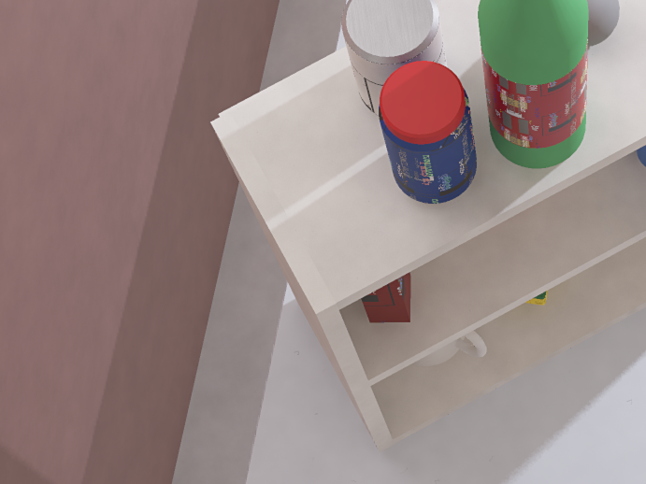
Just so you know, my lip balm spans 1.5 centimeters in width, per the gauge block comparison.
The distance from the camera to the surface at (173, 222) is 223 centimeters.
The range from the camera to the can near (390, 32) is 124 centimeters.
